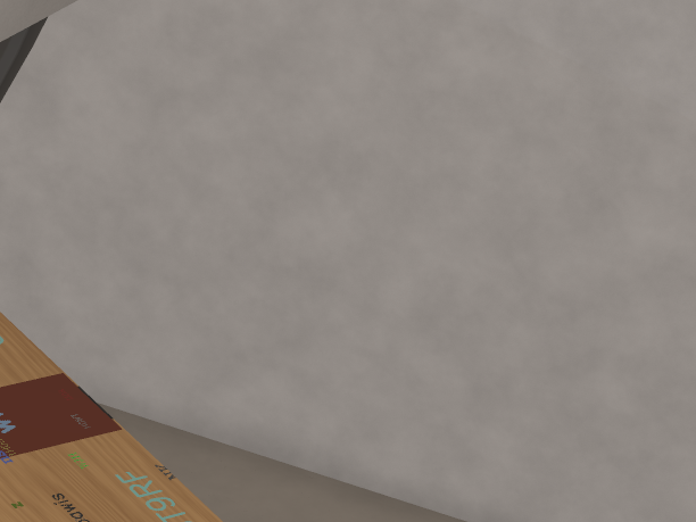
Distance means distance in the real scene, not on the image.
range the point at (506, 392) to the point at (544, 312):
10 cm
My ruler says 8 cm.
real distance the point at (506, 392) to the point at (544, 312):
8 cm
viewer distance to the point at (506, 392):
240 cm
